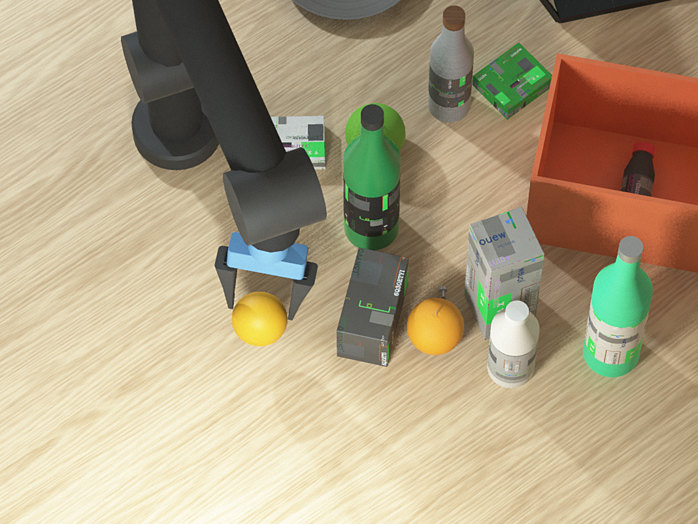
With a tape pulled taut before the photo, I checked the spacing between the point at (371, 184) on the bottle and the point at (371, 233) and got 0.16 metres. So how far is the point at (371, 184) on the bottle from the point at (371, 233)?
0.16 metres

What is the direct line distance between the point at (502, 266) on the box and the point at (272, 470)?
0.49 metres

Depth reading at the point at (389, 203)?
4.33 metres

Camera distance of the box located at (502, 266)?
4.16 metres

